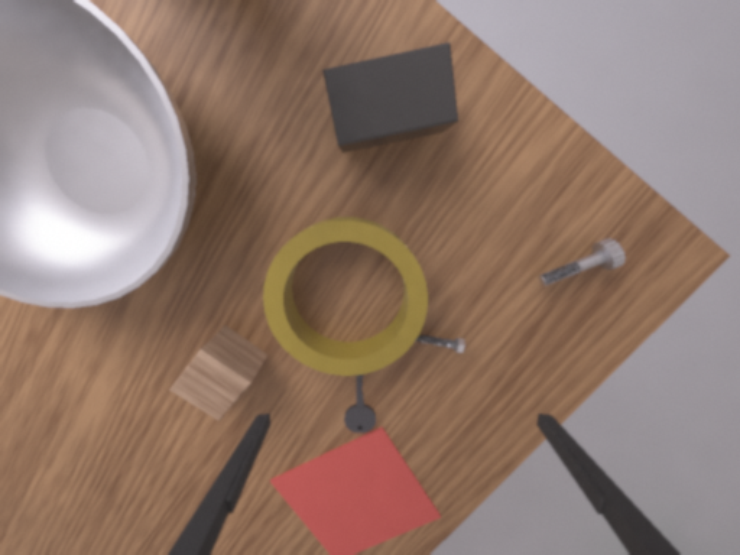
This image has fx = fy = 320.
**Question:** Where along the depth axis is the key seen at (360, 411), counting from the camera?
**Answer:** 240 mm

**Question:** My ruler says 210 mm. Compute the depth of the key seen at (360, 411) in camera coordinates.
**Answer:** 210 mm

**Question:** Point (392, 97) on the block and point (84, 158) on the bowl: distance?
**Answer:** 161 mm

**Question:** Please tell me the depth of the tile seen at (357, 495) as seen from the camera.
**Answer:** 231 mm

